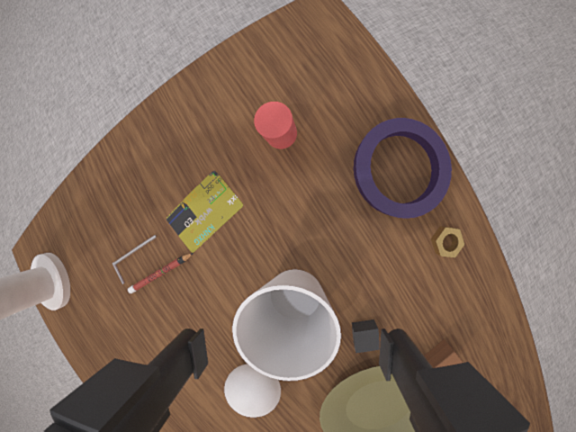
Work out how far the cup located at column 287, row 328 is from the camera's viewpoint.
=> 0.306 meters
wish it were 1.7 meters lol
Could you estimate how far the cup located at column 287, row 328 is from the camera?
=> 0.306 meters
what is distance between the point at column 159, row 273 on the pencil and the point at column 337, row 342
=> 0.231 meters
